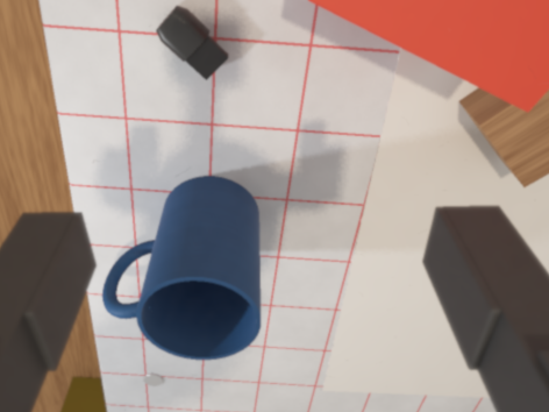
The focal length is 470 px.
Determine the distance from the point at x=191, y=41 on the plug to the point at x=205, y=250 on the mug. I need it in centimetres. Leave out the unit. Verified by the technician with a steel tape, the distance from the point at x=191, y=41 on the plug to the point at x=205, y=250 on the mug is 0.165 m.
16.5

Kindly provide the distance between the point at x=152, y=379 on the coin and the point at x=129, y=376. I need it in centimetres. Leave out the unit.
3.3

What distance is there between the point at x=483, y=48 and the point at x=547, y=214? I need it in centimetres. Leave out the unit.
30.8

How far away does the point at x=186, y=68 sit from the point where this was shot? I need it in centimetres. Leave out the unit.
39.4

